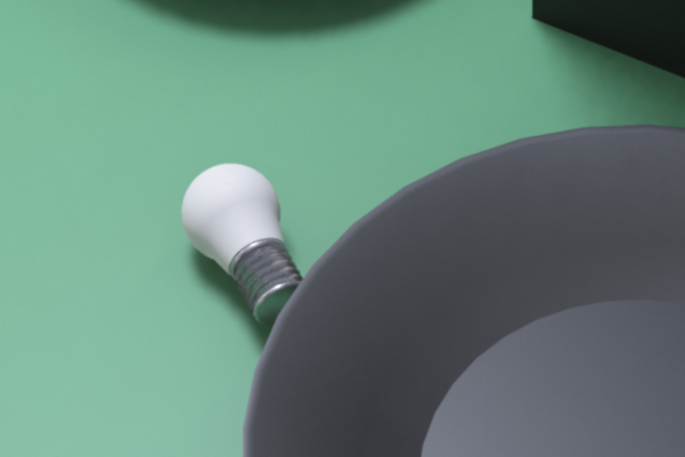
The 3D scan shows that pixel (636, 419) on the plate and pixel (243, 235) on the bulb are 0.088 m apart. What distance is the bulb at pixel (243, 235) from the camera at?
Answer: About 0.551 m
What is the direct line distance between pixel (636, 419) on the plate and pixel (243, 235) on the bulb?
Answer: 0.088 m
